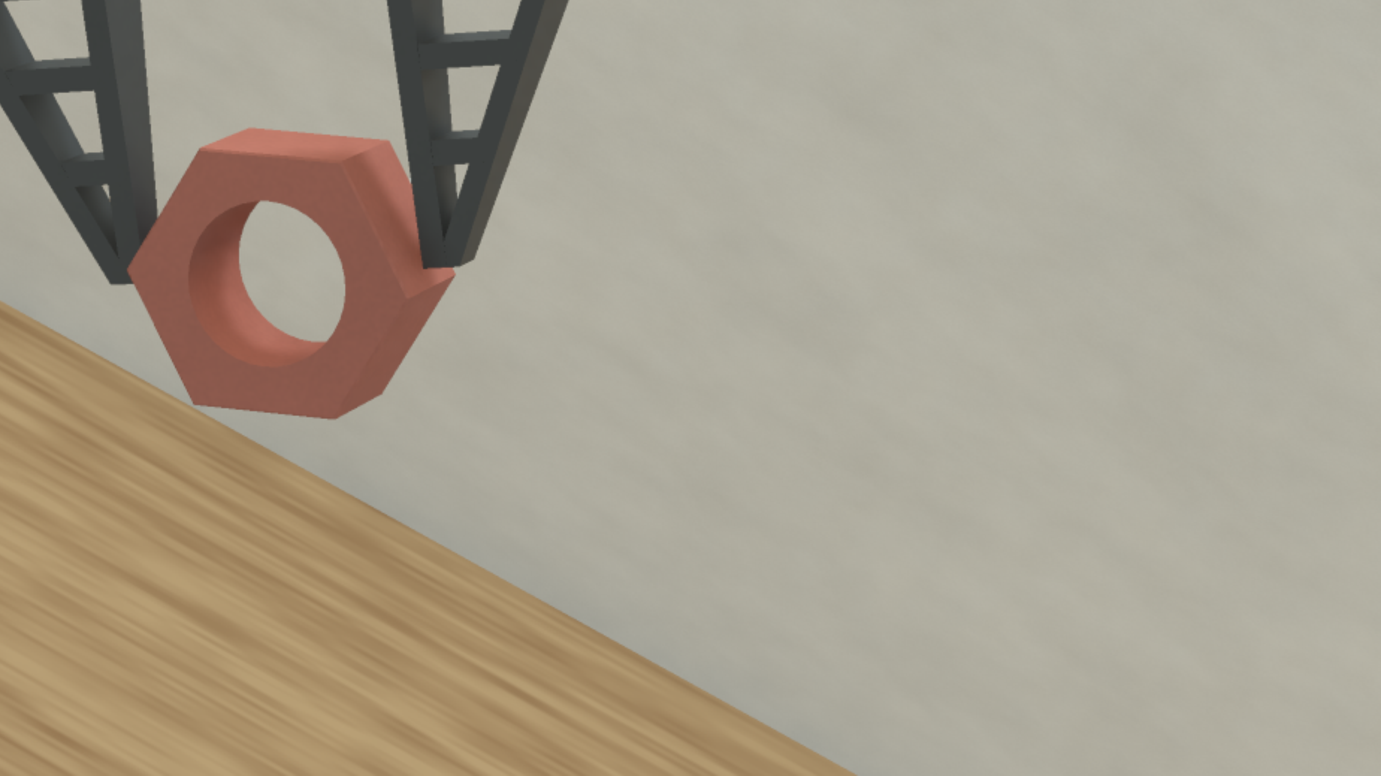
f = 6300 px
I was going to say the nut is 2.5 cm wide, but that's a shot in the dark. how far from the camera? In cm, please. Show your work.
True size ~ 3.5 cm
Opposite edges: (160, 337), (415, 209)
Size in the image = sqrt((415 - 160)**2 + (337 - 209)**2) = 285 px
Depth = focal length * true size / size in the image = 6300 * 3.5 / 285 = 77.4 cm
